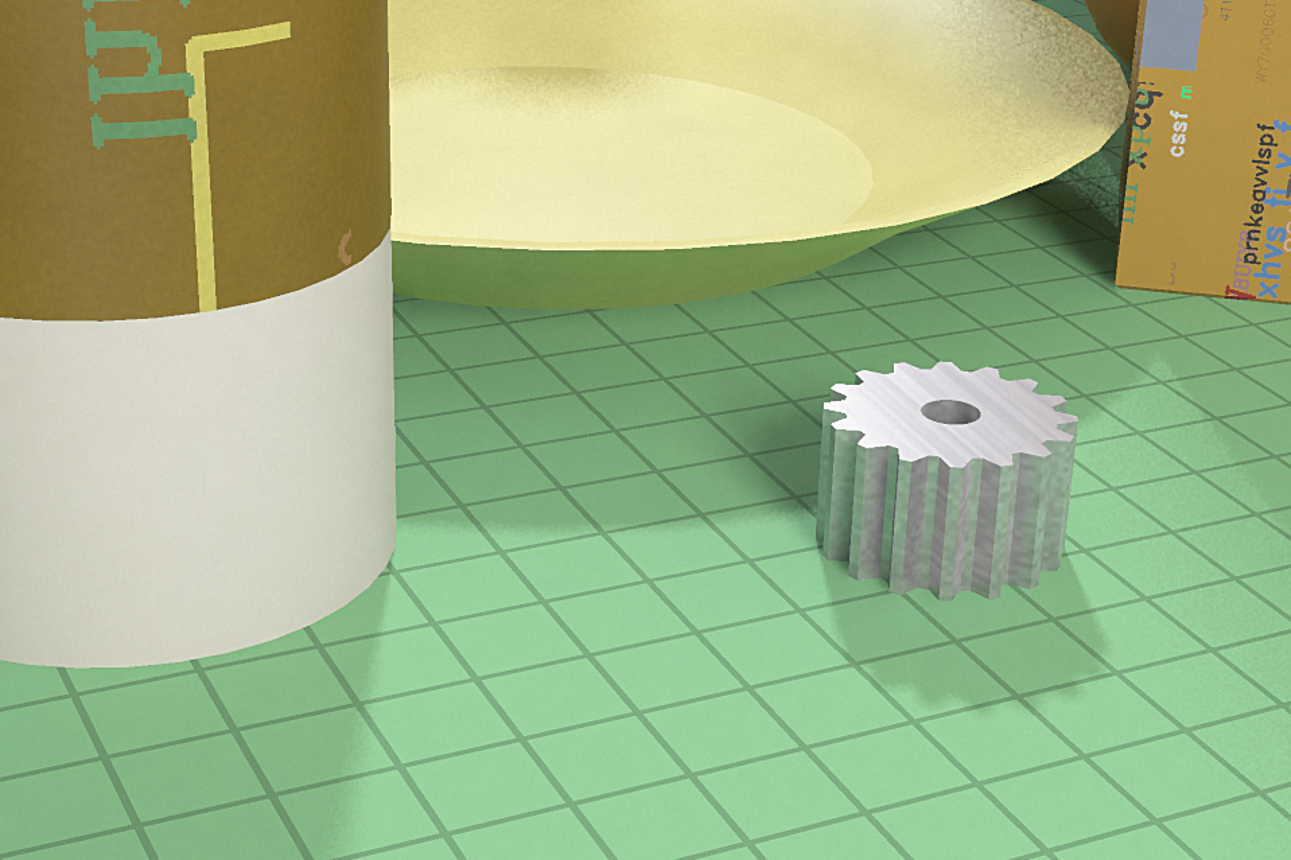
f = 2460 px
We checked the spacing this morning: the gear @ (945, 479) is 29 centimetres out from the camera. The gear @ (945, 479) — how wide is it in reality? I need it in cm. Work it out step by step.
Distance from the camera = 29.0 cm (given)
Endpoints: (820, 467), (1069, 495)
Size in the image = √((1069 − 820)² + (495 − 467)²) = 251 px
True size = distance from the camera × size in the image / focal length = 29.0 × 251 / 2460 = 3.0 cm
